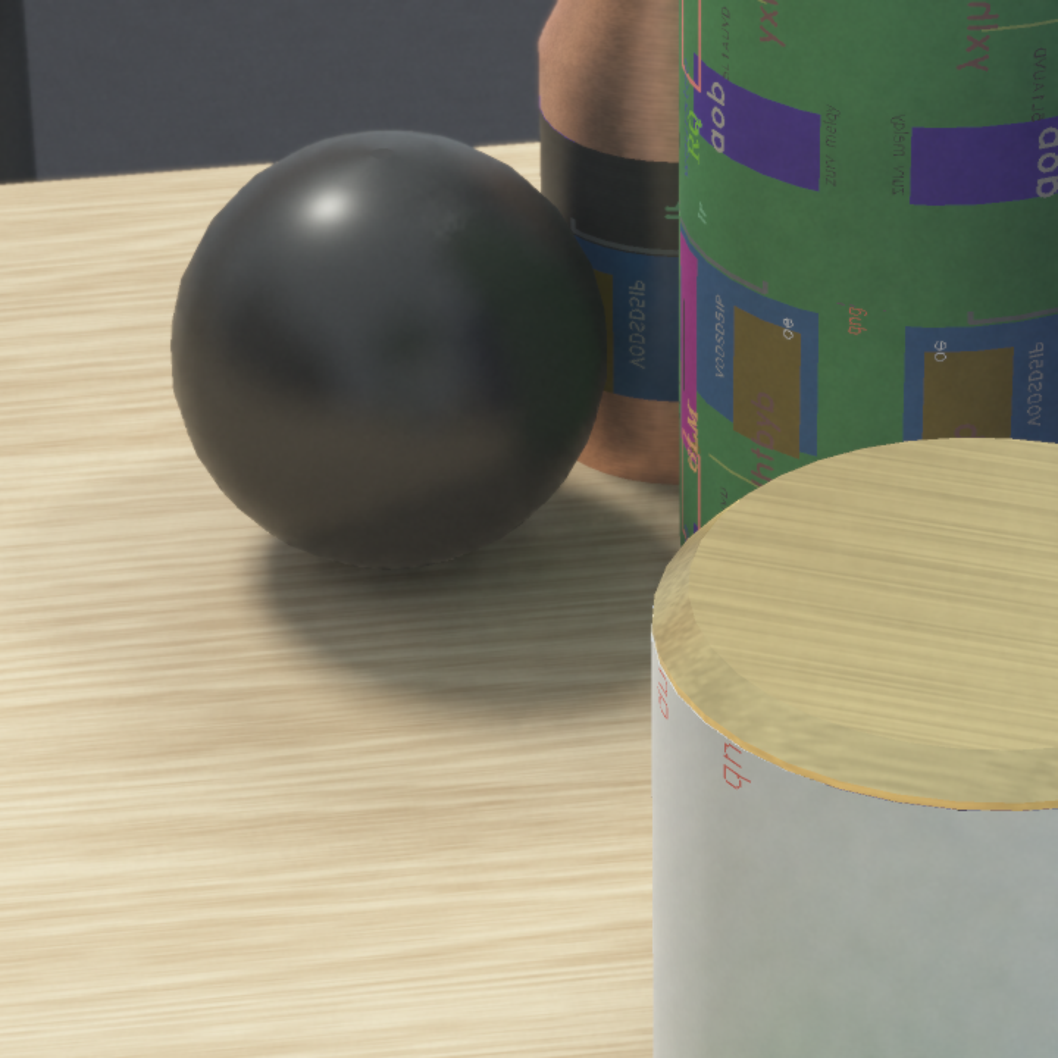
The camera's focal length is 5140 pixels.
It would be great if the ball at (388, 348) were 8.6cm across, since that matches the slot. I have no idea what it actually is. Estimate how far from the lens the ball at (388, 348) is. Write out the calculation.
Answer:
Actual span ~ 6.5 cm
Edges: (171, 348), (606, 348)
Apparent span = 606 - 171 = 435 px
Depth = focal length * actual span / apparent span = 5140 * 6.5 / 435 = 76.8 cm
